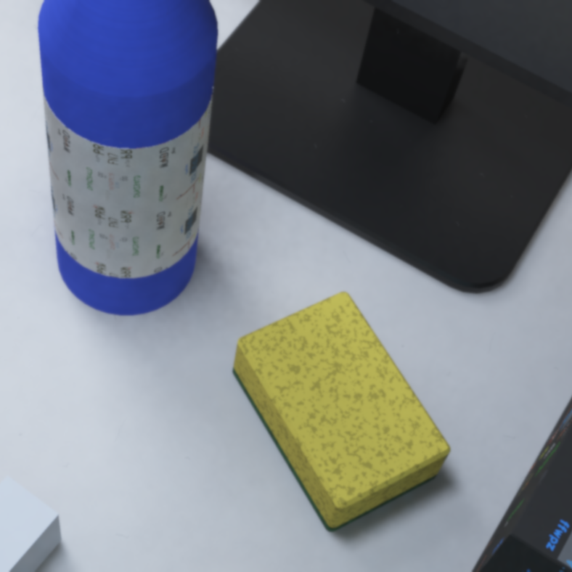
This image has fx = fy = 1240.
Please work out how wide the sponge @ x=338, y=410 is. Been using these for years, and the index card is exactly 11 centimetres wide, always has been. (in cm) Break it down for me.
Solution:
Distance ≈ 62.6 cm
Edges: (275, 445), (399, 371)
Size in pixels = √((399 - 275)² + (445 - 371)²) = 144 px
Actual size = distance × size in pixels / focal length = 62.6 × 144 / 1240 = 7.3 cm
